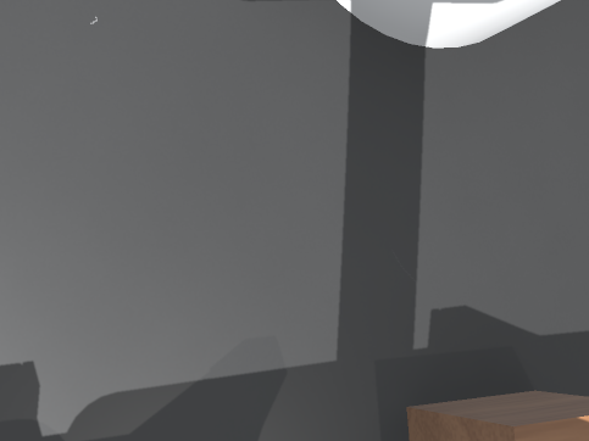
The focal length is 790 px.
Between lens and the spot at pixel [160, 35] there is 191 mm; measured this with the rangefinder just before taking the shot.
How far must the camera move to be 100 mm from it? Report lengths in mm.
That would be 91 mm.

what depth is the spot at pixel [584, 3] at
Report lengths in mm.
The camera is 249 mm from the spot at pixel [584, 3].

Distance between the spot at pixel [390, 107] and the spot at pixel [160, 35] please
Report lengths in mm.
Straight line: 65 mm.

